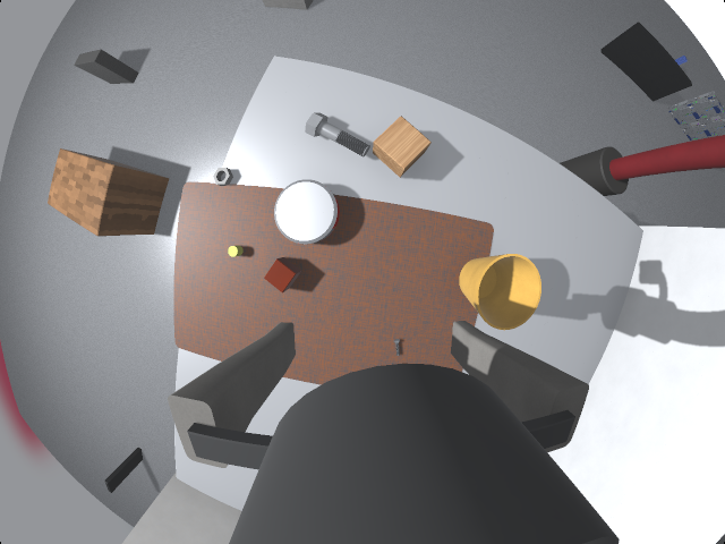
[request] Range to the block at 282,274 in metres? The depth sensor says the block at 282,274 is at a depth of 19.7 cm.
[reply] 0.197 meters
